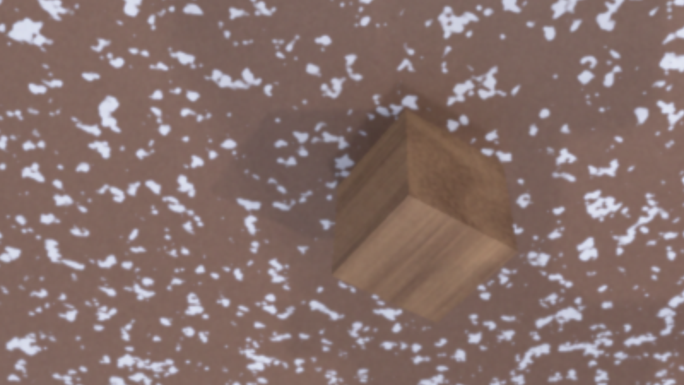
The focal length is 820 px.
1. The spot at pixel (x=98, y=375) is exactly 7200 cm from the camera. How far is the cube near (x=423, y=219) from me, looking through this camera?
20.1 cm
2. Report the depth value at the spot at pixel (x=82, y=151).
23.6 cm
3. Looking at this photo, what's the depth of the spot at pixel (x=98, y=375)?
7200 cm can't be right. It looks like about 30.8 cm.
